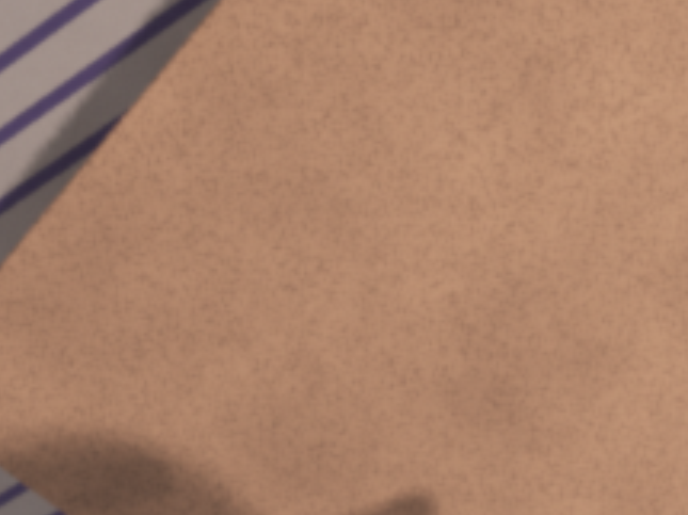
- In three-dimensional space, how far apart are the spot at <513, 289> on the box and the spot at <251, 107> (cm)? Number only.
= 7.3
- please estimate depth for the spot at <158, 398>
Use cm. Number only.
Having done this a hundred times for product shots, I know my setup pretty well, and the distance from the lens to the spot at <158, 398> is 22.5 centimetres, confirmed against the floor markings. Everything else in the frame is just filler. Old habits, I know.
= 22.5
